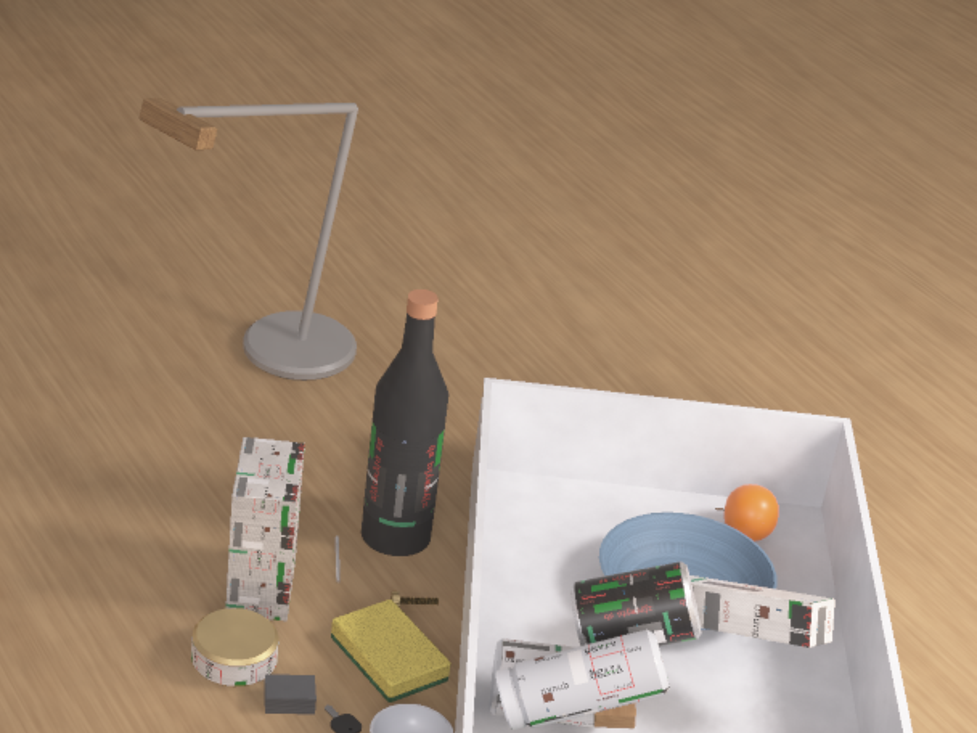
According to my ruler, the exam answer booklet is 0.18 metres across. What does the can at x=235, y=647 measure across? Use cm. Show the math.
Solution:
Distance from the camera ≈ 201.9 cm
Endpoints: (192, 647), (277, 647)
Size in the image = 277 - 192 = 85 px
Focal length ≈ 2070 px
True size = distance from the camera * size in the image / focal length = 201.9 * 85 / 2070 = 8.3 cm
